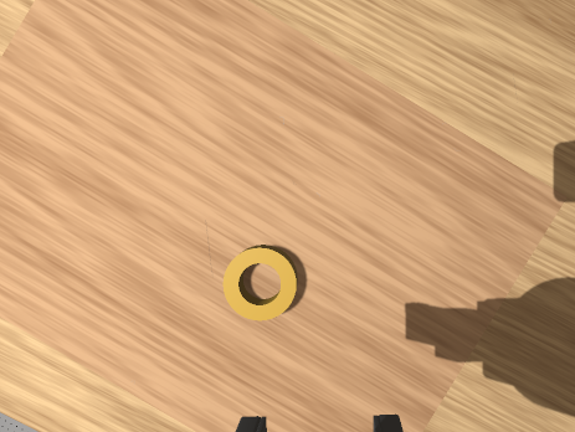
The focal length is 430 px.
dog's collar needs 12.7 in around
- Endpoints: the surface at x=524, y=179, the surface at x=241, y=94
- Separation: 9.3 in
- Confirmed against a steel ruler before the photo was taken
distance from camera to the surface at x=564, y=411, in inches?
13.2
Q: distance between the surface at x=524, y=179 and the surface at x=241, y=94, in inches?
9.3
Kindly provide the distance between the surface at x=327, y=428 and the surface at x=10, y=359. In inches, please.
10.2
